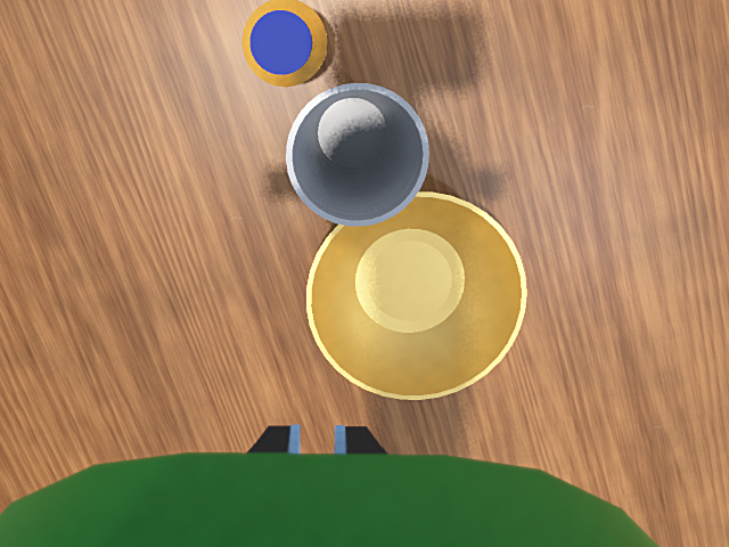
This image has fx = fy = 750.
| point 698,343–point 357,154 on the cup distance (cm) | 26 |
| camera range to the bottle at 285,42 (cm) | 36 |
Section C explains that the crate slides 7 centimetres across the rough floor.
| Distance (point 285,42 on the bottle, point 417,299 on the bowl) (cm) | 20 |
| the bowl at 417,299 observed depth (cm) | 50 |
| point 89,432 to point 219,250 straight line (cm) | 17 |
